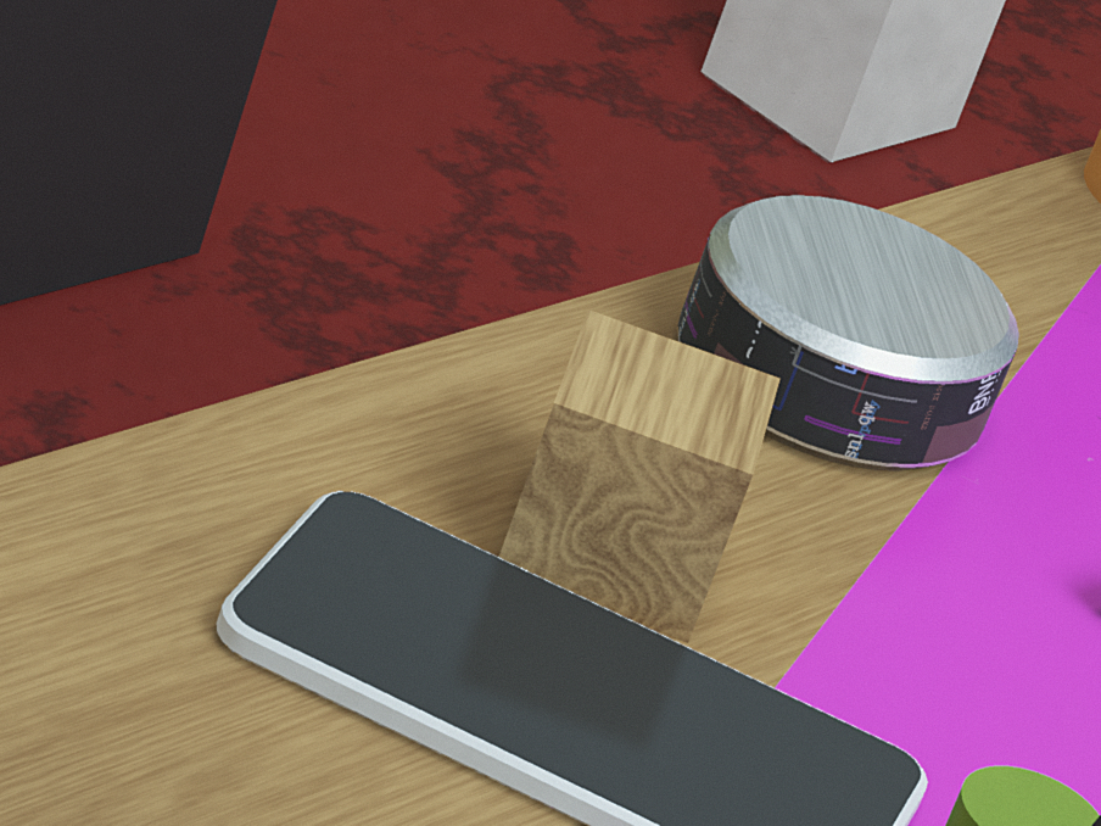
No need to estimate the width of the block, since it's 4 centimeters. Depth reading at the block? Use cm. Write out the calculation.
Real span ≈ 4.0 cm (given)
Edge pixels: (541, 441), (738, 512)
Span in the image = √((738 - 541)² + (512 - 441)²) = 209 px
Focal length ≈ 4890 px
Depth = focal length · real span / span in the image = 4890 · 4.0 / 209 = 93.6 cm
